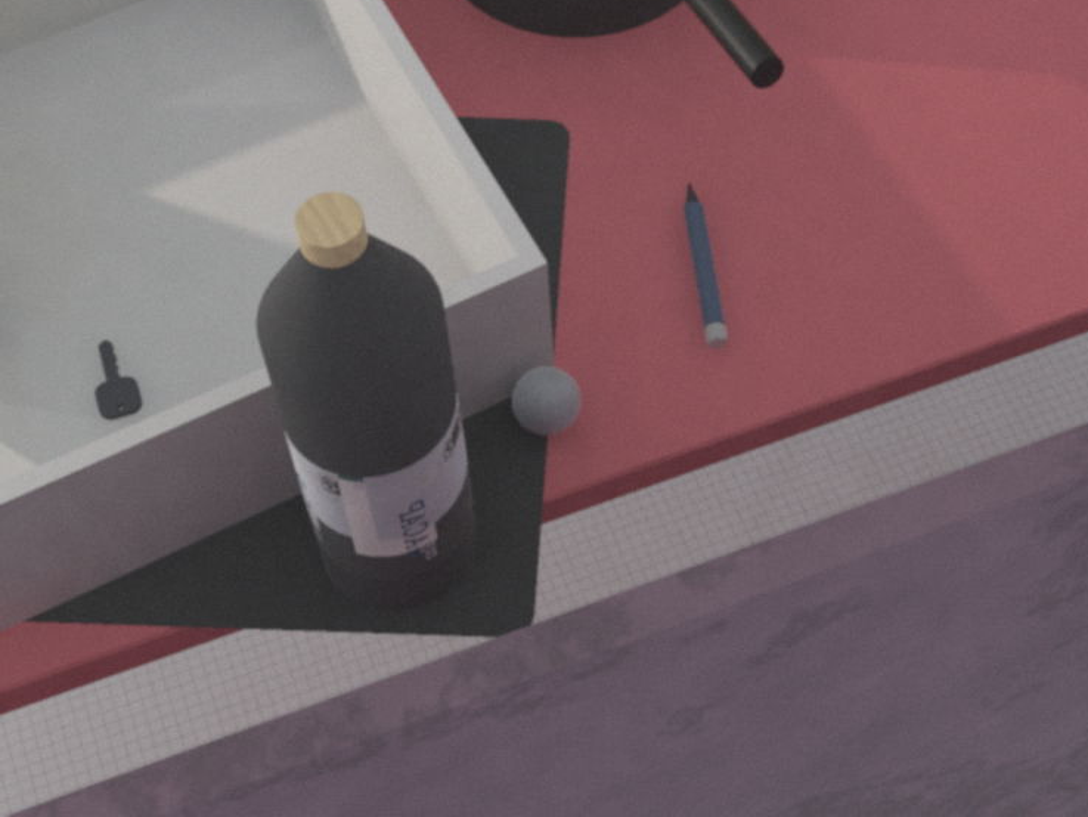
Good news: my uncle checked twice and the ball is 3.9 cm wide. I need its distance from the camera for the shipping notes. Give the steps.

True size ≈ 3.9 cm (your figure)
Endpoints: (522, 425), (570, 377)
Size in pixels = √((570 − 522)² + (425 − 377)²) = 68 px
Focal length ≈ 2070 px
Depth = focal length × true size / size in pixels = 2070 × 3.9 / 68 = 118.7 cm
